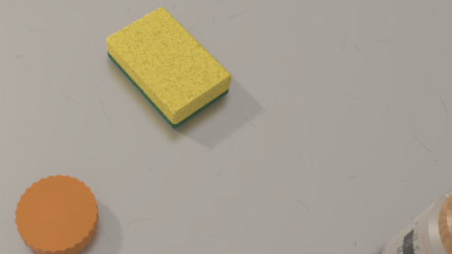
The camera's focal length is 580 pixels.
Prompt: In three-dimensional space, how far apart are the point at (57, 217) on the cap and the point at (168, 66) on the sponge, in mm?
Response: Looks like 147 mm.

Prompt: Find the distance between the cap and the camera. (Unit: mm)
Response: 402 mm from the camera.

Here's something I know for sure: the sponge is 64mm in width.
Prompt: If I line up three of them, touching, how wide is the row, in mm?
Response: That comes to 192 mm.

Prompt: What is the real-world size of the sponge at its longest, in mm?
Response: 94 mm.

